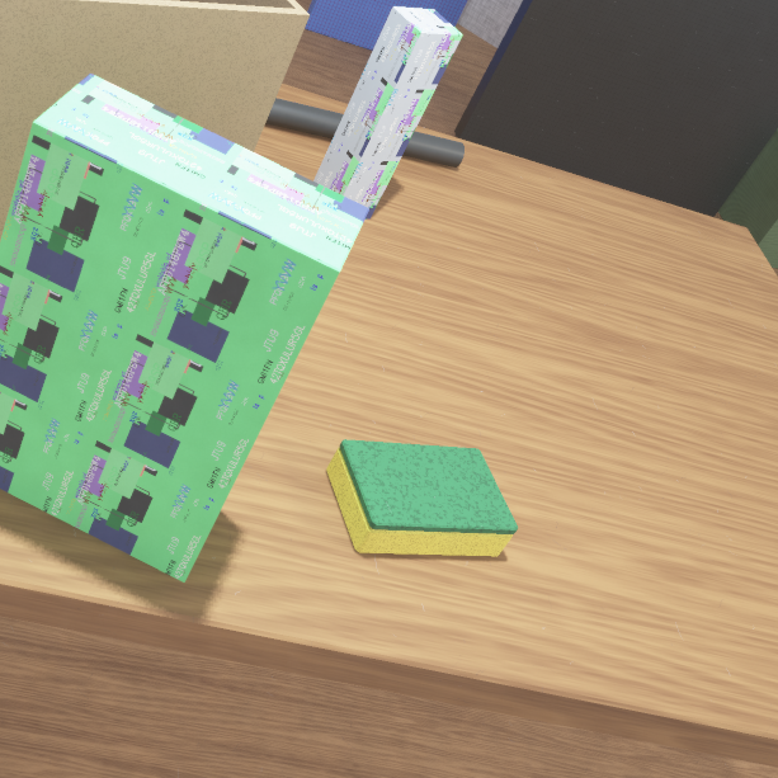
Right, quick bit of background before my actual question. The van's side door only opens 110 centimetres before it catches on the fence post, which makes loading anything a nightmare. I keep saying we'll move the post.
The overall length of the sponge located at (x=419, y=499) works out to 10.6 centimetres.
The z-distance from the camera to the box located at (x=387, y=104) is 89.2 centimetres.
